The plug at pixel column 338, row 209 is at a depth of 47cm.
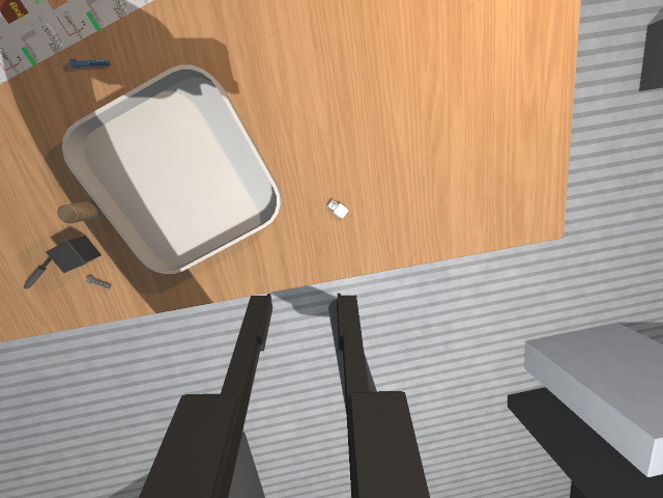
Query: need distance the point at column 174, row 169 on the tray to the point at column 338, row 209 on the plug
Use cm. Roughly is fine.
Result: approx. 27cm
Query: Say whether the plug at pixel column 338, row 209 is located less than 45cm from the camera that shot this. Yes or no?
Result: no
